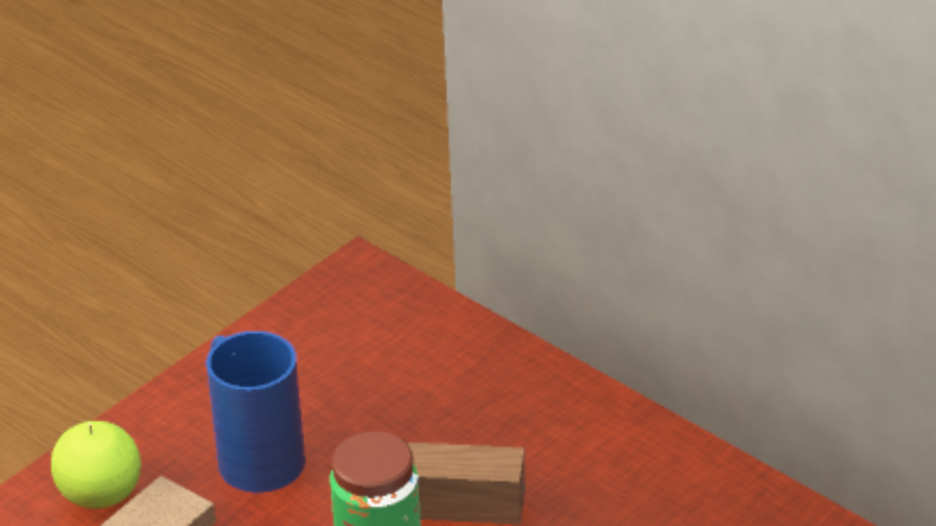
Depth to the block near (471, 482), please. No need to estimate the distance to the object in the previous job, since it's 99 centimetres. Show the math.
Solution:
Actual span ≈ 7.9 cm
Opposite edges: (420, 481), (524, 486)
Span in the image = √((524 − 420)² + (486 − 481)²) = 104 px
Focal length ≈ 3320 px
Distance from the camera = focal length × actual span / span in the image = 3320 × 7.9 / 104 = 252.2 cm
